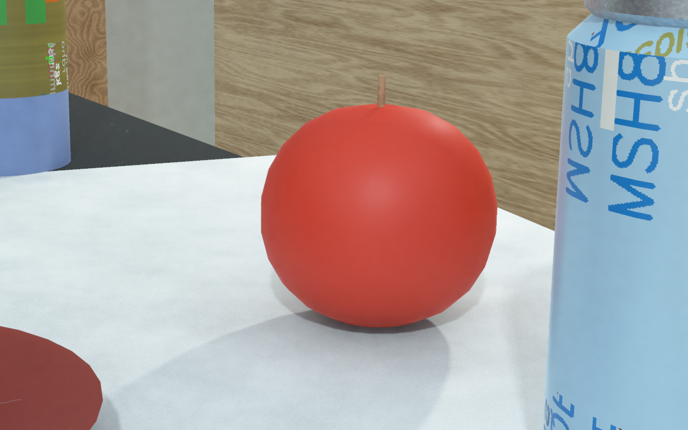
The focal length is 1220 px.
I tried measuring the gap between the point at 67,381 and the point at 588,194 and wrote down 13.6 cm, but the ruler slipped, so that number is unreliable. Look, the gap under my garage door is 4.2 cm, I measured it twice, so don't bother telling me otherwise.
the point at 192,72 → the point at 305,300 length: 296.4 cm.
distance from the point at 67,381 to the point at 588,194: 14.4 cm.
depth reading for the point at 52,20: 62.7 cm.
